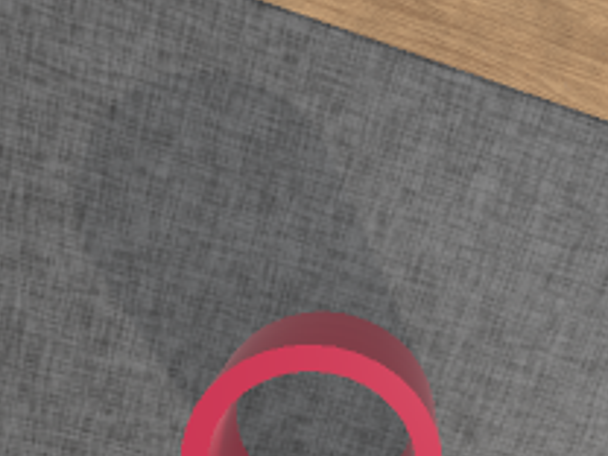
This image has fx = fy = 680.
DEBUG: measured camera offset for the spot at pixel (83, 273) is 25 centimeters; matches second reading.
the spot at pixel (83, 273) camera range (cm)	25
